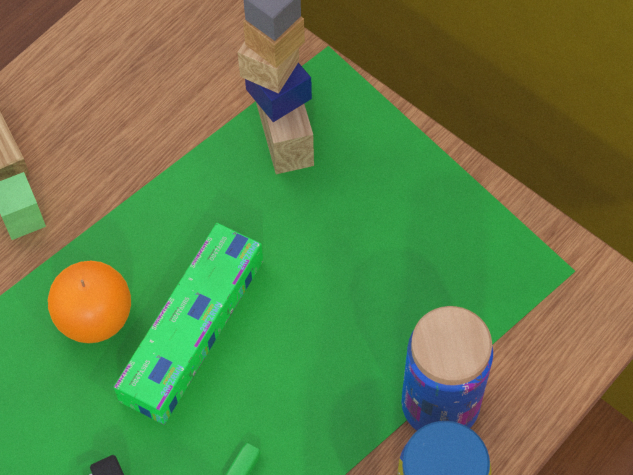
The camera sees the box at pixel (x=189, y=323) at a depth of 125.1 centimetres.
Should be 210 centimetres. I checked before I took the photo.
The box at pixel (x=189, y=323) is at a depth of 210 centimetres.
